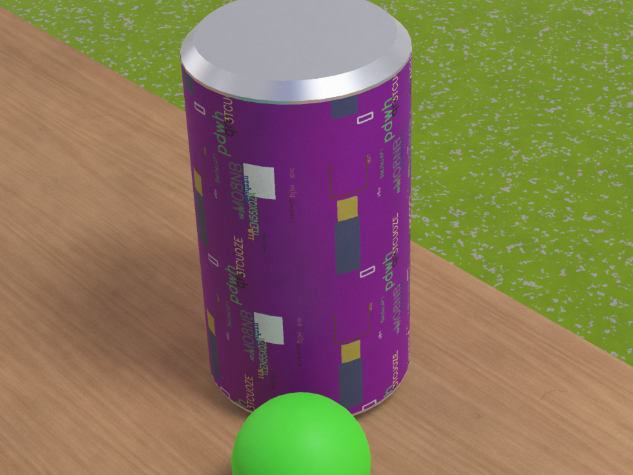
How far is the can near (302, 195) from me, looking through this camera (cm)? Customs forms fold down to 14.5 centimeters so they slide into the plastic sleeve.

39.2

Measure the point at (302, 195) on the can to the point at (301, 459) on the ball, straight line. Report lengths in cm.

7.2

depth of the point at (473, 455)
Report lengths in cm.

43.1

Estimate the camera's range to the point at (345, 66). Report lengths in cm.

38.2

